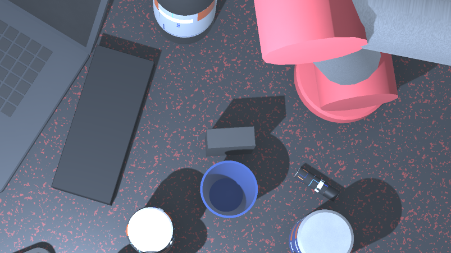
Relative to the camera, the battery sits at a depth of 4.7ft.
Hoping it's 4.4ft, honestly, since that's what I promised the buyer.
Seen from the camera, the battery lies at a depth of 4.7ft.
